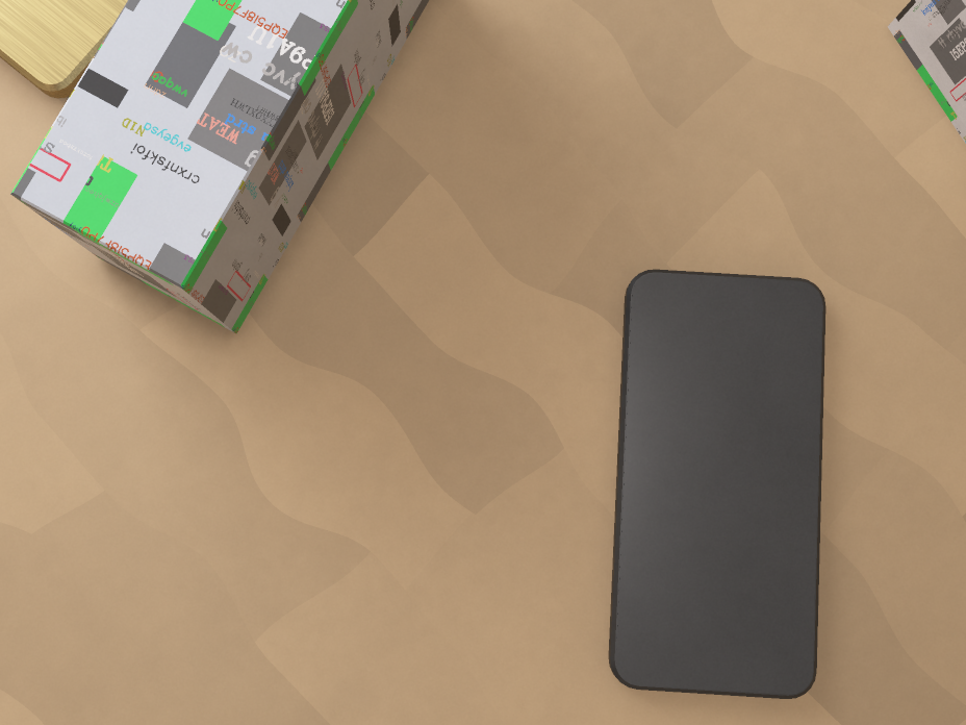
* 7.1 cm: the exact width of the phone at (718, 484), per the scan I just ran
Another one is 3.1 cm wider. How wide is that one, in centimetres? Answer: 10.2 cm
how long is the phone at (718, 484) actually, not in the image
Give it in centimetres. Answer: 14.6 cm
